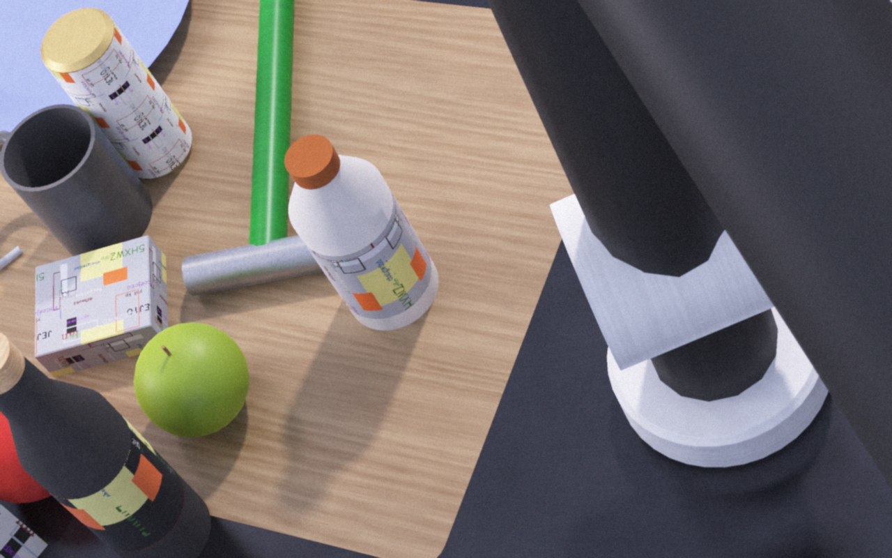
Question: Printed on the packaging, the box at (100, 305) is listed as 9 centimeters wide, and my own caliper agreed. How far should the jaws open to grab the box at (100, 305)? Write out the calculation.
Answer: Actual size = 9.0 cm (from the question)
Answer: 9.0 cm
